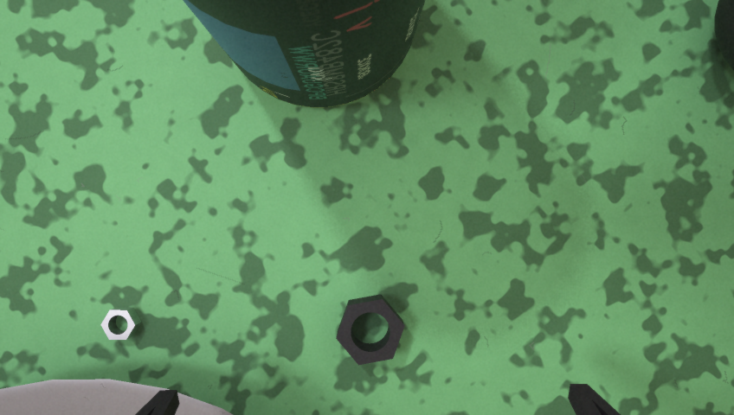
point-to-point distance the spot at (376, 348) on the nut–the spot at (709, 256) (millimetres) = 118
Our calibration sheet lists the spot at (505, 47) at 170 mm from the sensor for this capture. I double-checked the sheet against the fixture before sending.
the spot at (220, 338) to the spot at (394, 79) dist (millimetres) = 106
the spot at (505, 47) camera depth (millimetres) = 170
